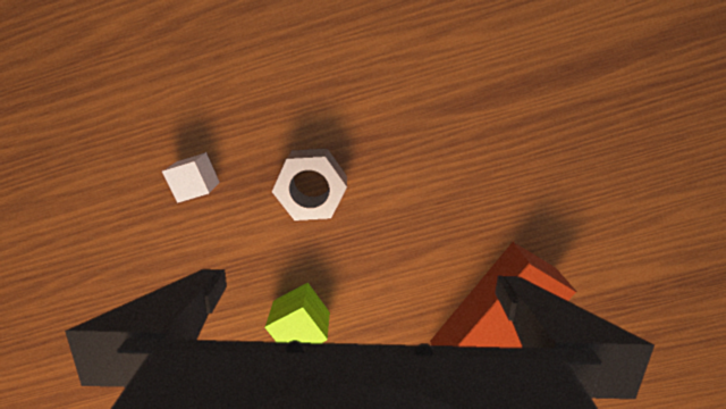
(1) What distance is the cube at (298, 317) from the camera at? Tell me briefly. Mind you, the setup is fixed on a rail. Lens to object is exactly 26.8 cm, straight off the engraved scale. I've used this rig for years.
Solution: Based on your figure, 26.8 cm.
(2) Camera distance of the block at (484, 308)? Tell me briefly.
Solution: That's 27.2 cm.
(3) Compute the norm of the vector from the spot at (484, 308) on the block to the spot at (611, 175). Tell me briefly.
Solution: Straight line: 11.8 cm.
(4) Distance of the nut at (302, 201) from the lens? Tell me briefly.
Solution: Depth: 25.7 cm.
